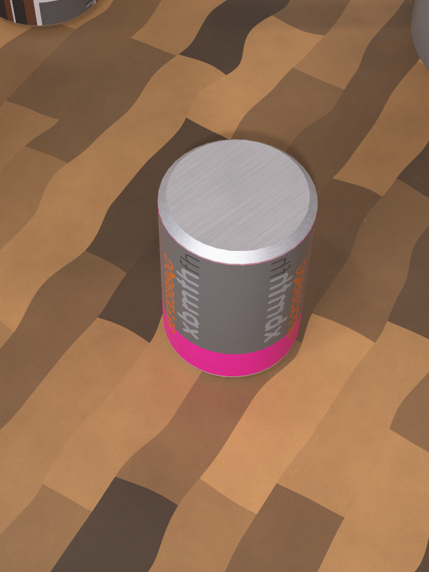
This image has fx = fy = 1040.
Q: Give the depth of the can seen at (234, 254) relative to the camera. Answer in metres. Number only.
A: 0.457
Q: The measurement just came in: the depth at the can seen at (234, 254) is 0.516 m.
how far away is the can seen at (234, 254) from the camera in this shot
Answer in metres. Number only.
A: 0.516
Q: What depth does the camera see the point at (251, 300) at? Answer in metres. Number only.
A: 0.545
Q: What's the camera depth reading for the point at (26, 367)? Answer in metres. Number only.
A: 0.619
